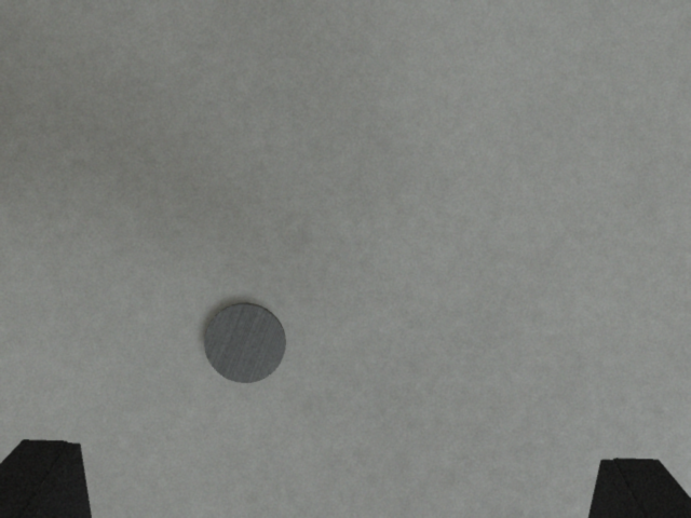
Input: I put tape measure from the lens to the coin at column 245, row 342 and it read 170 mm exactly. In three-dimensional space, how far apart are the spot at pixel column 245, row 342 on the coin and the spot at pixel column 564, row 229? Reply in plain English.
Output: The vector from the spot at pixel column 245, row 342 on the coin to the spot at pixel column 564, row 229 has a length of 88 mm.
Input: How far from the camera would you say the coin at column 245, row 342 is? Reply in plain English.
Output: Relative to the camera, the coin at column 245, row 342 sits at a depth of 170 mm.
